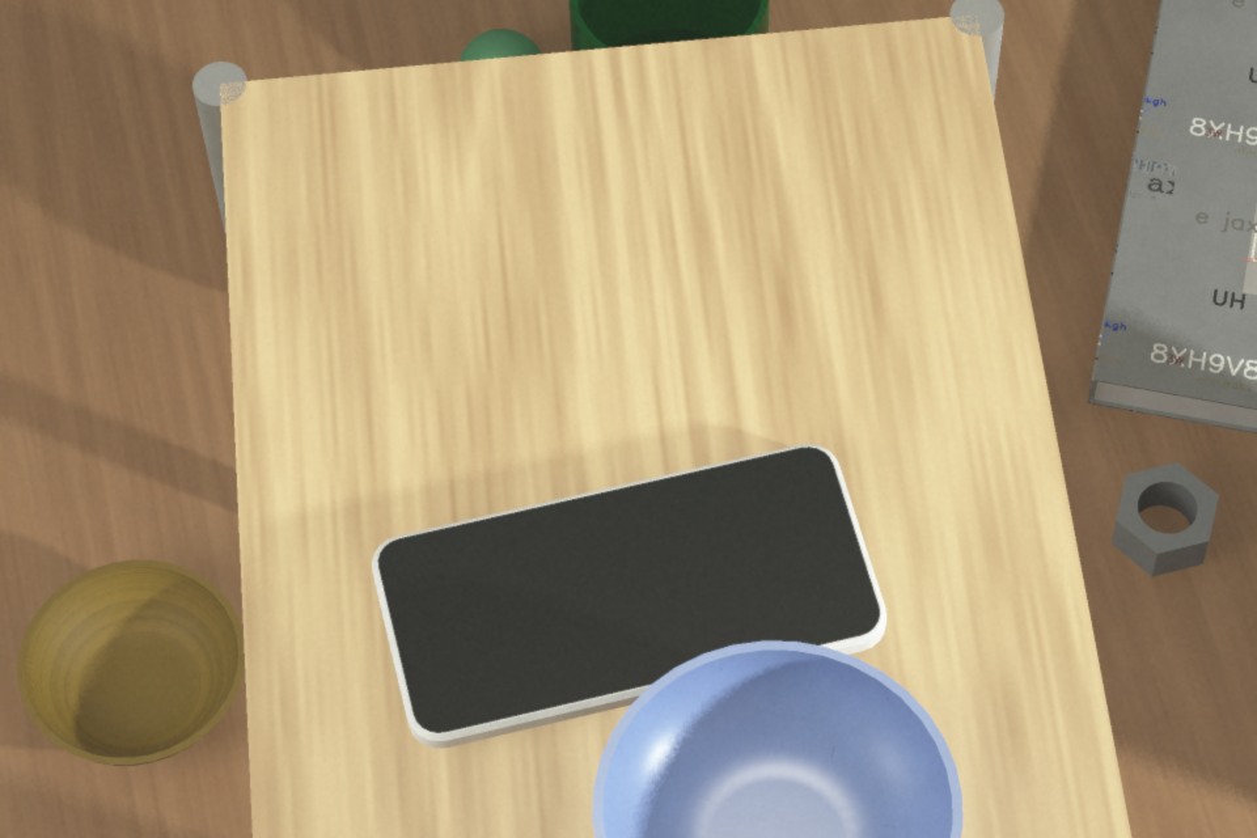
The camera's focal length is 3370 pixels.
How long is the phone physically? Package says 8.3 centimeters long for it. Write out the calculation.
Actual size ≈ 8.3 cm (given)
No estimate is needed, so the answer is 8.3 cm.
